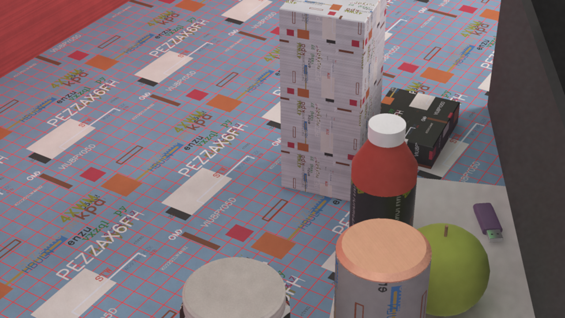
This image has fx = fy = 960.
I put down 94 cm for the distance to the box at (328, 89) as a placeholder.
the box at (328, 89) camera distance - 84 cm
